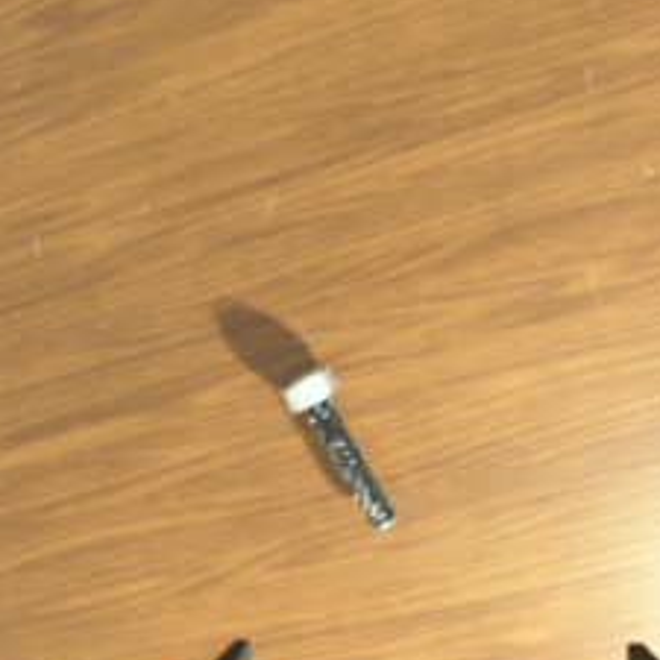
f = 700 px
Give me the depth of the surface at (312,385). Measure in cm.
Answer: ~28.1 cm.
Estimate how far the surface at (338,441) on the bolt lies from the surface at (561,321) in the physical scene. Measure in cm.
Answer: ~10.5 cm.
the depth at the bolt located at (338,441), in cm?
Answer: ~28.8 cm.
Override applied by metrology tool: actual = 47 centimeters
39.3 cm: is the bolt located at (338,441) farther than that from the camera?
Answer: Yes.
